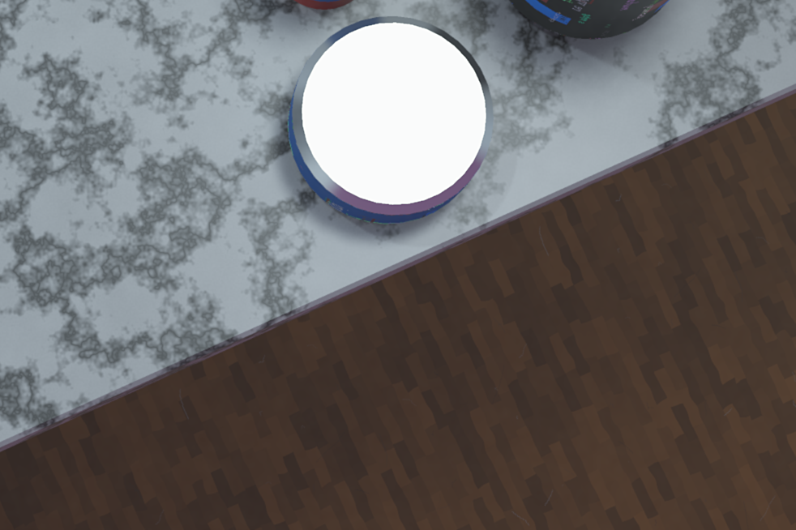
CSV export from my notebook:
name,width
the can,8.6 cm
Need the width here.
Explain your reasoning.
Actual span = 8.6 cm (from the question)
Answer: 8.6 cm
